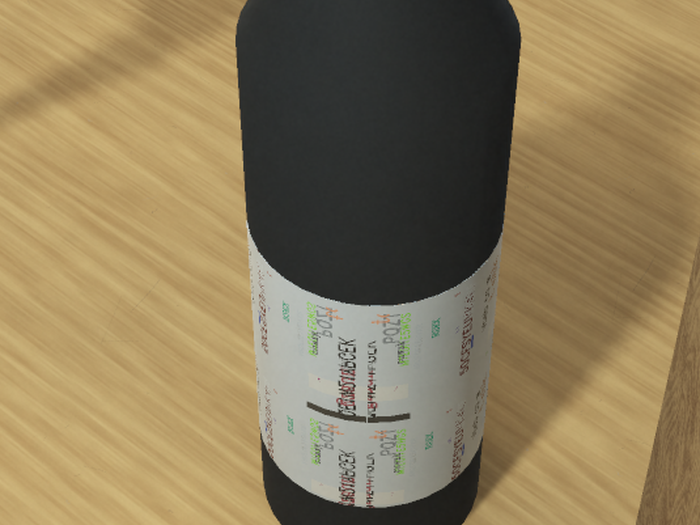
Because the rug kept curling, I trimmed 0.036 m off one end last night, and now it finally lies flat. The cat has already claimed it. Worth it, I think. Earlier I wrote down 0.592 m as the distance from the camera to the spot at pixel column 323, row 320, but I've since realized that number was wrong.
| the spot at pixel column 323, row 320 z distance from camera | 0.574 m |
